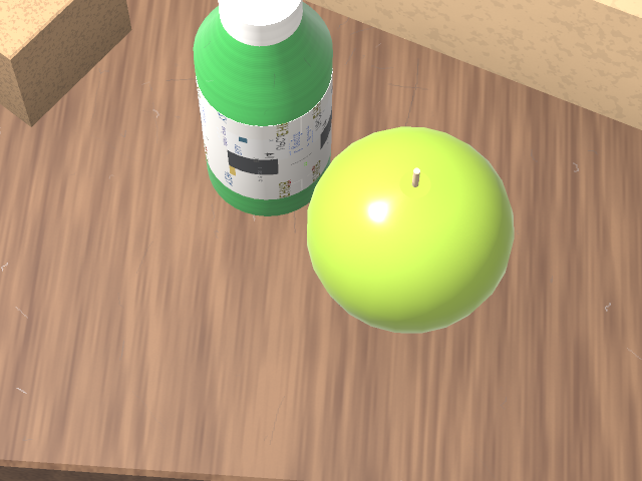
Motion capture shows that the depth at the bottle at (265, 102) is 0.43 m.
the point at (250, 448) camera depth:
0.46 m
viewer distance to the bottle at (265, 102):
0.43 m
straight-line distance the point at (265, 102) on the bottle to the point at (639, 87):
0.13 m
